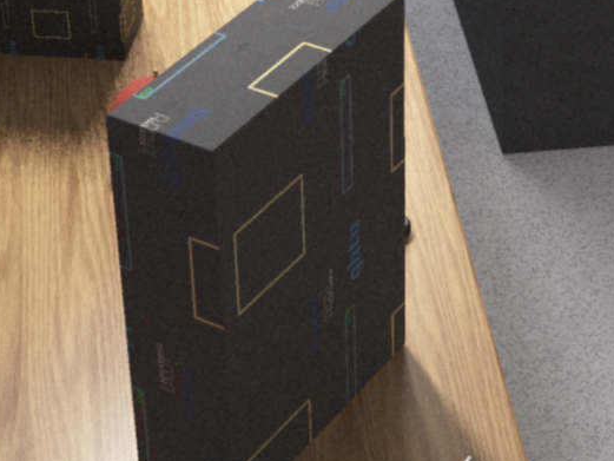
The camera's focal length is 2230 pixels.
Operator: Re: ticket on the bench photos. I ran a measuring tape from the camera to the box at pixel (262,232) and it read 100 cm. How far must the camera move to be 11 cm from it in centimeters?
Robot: 89 cm
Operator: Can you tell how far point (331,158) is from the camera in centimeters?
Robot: 103.6 cm
